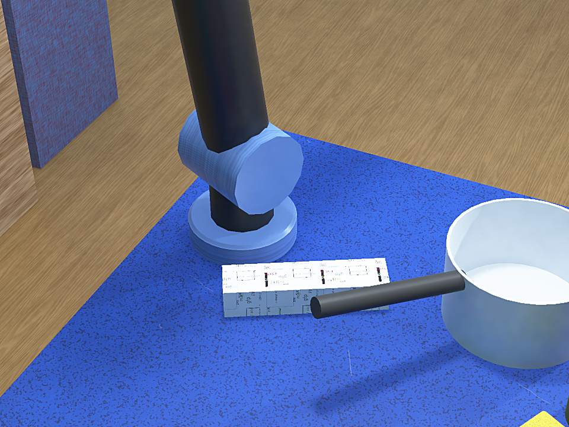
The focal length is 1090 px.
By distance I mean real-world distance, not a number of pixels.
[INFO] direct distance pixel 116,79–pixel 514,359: 75.4in
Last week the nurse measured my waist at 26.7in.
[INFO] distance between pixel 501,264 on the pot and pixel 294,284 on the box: 9.9in
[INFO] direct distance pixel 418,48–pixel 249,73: 75in
